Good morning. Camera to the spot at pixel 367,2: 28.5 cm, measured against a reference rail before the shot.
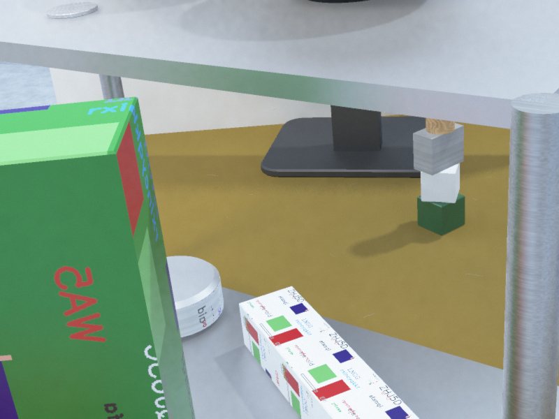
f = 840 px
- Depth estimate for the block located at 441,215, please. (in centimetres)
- 61.3 cm
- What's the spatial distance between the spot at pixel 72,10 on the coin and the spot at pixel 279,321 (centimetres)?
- 22.7 cm
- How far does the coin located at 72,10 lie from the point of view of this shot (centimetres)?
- 31.1 cm
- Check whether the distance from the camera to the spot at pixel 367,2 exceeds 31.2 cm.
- No
